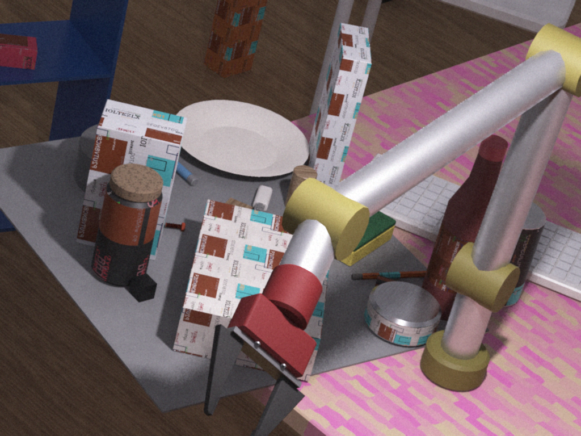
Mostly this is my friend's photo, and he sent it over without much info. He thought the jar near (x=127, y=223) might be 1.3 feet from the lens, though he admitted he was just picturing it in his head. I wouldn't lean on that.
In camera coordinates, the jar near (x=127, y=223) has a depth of 6.8 feet.
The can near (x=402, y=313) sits 7 feet from the camera.
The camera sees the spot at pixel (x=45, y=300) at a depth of 10.7 feet.
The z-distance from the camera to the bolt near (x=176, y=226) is 7.4 feet.
